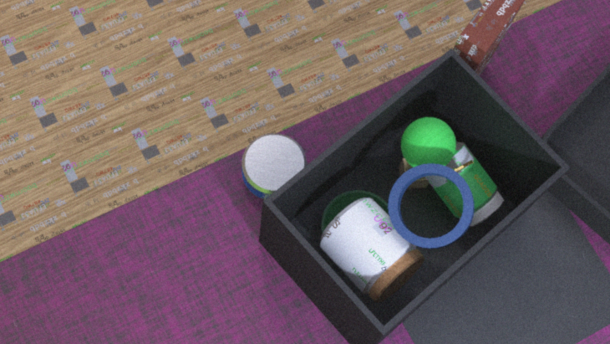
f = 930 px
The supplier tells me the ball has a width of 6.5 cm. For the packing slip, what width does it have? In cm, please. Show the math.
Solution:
Physical span ~ 6.5 cm, as given
There's nothing to calculate: the width is 6.5 cm.
